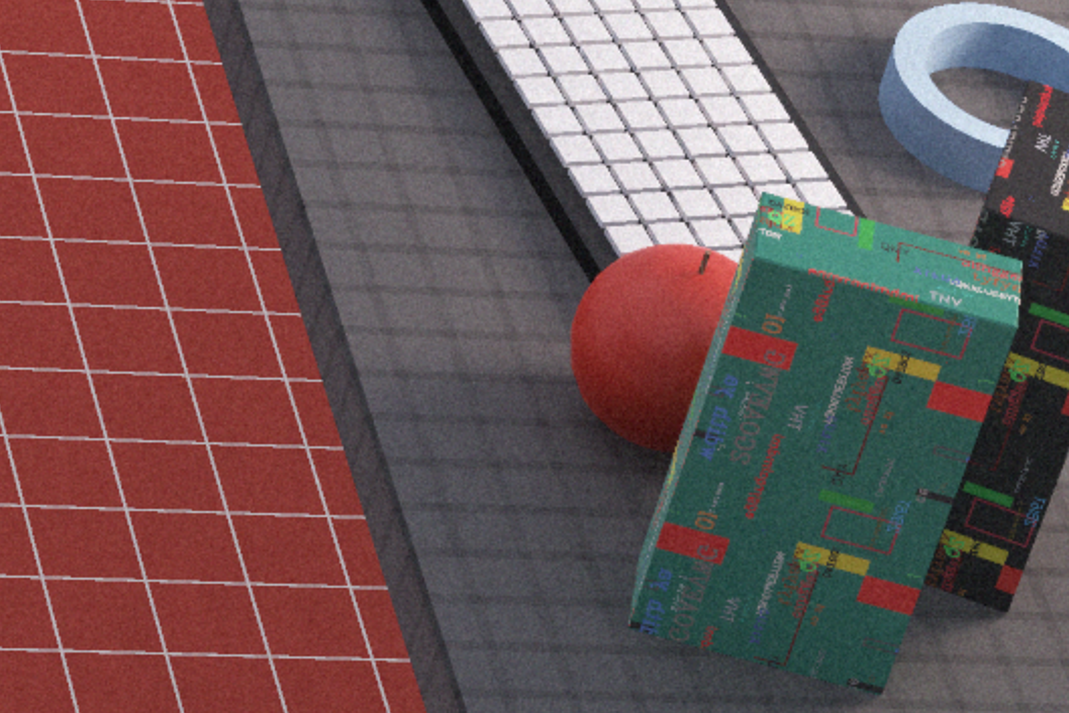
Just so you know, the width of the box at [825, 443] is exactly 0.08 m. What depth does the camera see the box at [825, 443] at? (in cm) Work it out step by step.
True span = 8.0 cm (given)
Edges: (692, 400), (956, 489)
Apparent span = √((956 - 692)² + (489 - 400)²) = 279 px
Focal length ≈ 7150 px
Distance = focal length × true span / apparent span = 7150 × 8.0 / 279 = 205.0 cm
